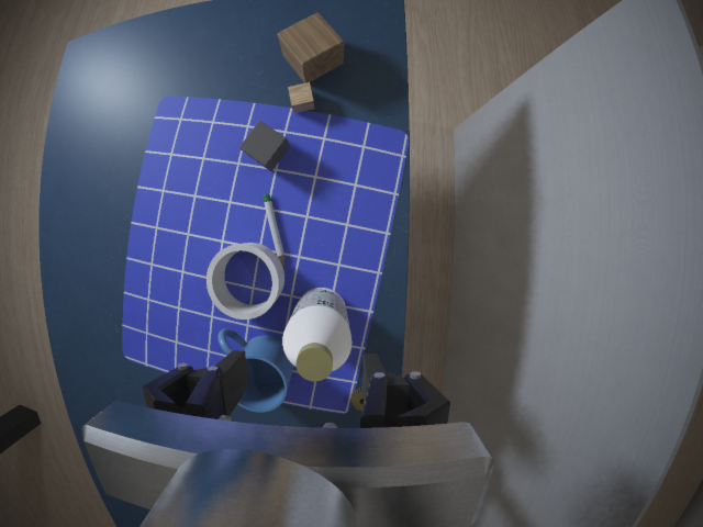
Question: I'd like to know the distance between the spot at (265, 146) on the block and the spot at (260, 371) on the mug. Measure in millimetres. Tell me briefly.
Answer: I get 299 millimeters.

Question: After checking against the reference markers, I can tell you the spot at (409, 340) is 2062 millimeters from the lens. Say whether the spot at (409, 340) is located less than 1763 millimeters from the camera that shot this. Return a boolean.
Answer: false

